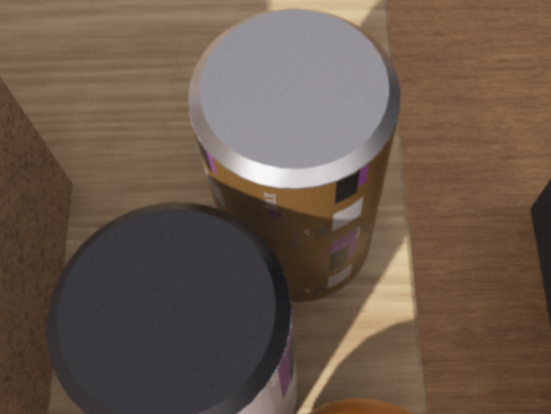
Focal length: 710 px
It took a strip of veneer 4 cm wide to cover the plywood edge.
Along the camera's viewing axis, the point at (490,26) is 128 cm out.
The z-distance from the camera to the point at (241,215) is 24 cm.
